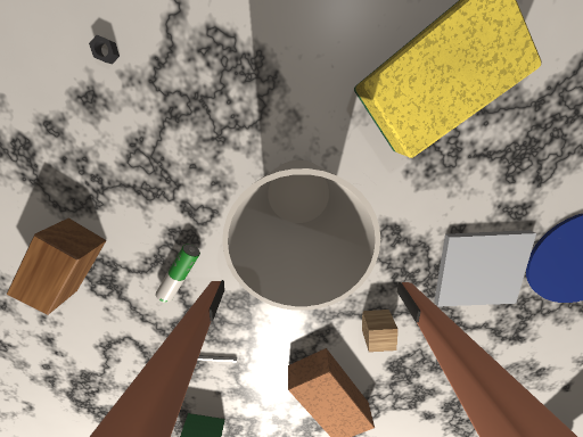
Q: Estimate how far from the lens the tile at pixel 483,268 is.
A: 274 mm
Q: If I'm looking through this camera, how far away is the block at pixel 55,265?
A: 241 mm
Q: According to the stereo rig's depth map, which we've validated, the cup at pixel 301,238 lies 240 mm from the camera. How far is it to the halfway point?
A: 120 mm
